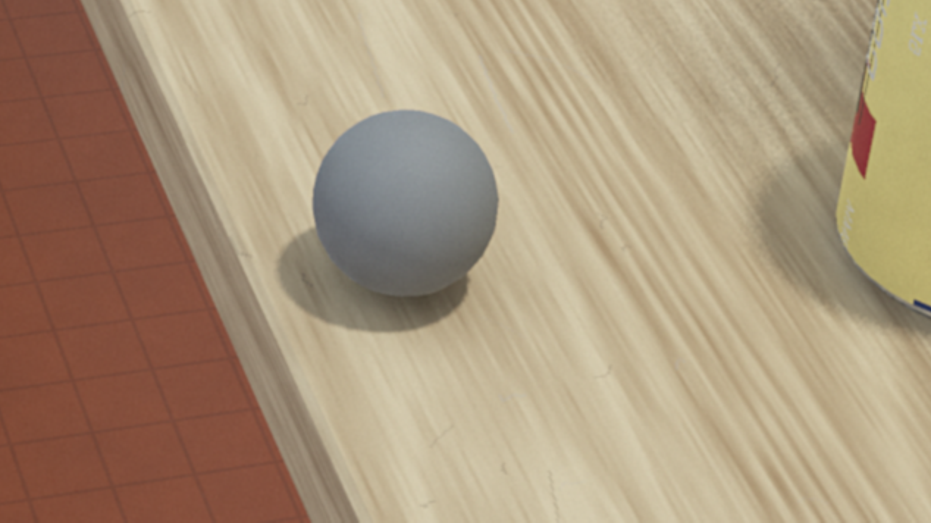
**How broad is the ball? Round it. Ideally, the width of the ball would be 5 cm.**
4 cm

